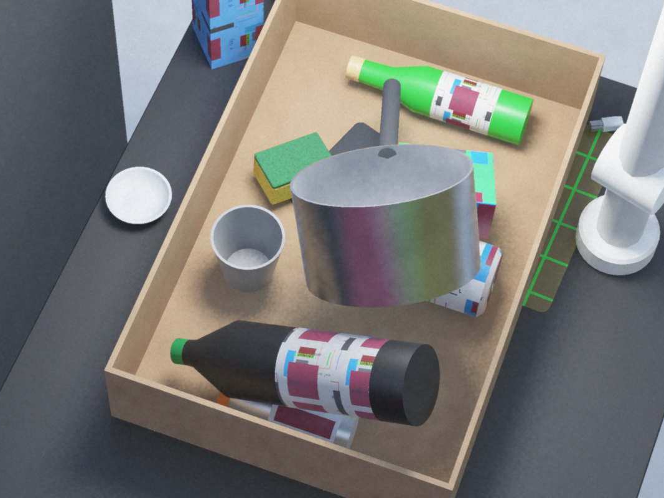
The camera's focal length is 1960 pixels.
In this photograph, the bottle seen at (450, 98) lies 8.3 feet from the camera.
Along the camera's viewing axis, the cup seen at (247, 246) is 8.1 feet out.
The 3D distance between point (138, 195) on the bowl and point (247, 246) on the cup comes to 0.5 feet.
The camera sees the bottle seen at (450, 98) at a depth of 8.3 feet.
